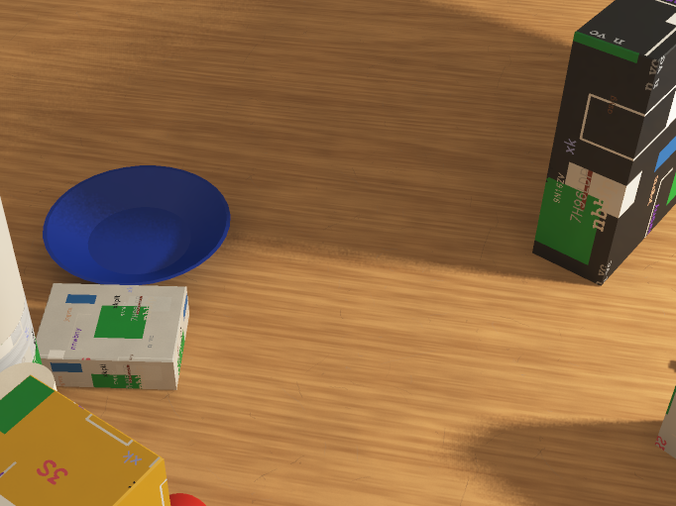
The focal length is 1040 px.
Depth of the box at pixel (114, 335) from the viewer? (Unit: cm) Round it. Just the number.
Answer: 69
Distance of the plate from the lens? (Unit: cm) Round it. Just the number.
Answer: 81
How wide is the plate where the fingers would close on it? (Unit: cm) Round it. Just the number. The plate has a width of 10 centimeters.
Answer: 10
